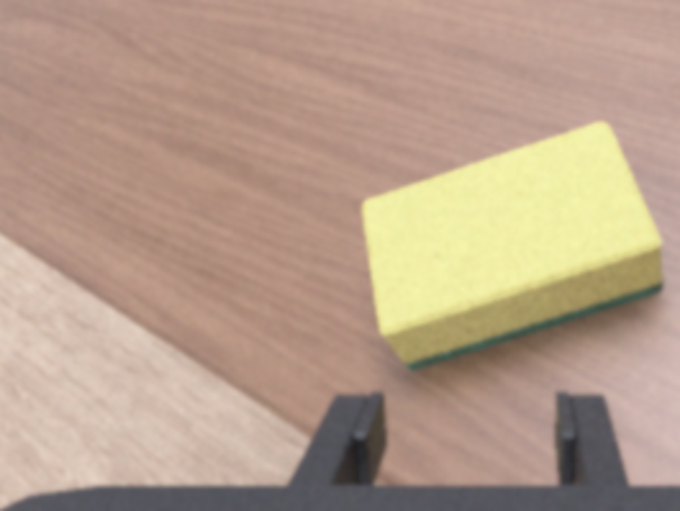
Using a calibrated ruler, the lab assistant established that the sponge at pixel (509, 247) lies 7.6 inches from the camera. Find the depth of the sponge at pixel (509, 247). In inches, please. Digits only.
7.6
